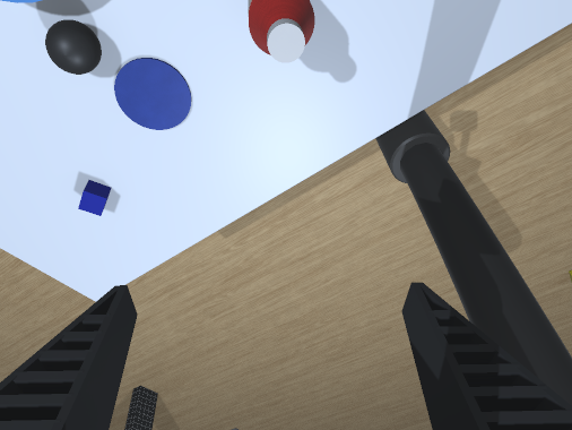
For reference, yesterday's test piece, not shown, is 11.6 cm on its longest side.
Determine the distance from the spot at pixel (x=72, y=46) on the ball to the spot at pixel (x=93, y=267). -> ~43 cm.
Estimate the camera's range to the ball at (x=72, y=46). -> ~42.7 cm.
